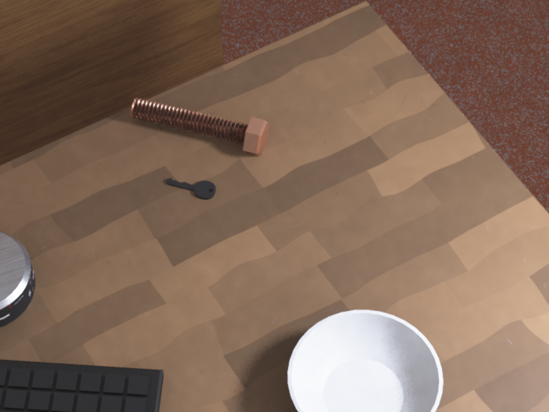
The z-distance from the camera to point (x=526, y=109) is 241.9 cm.
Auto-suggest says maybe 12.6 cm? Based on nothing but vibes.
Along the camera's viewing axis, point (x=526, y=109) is 241.9 cm out.
